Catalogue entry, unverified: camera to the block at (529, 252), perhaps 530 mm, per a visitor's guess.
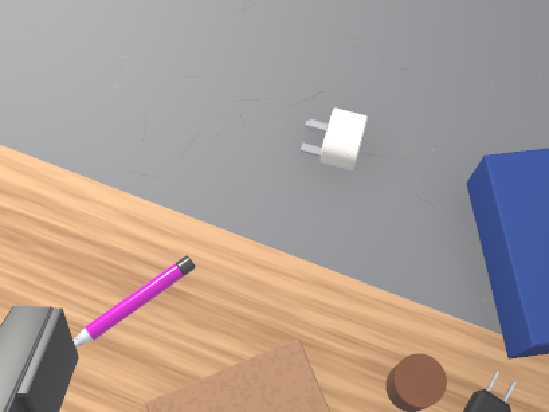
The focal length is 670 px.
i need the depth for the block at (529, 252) 446 mm
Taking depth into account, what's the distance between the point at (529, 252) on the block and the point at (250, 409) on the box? 213 mm
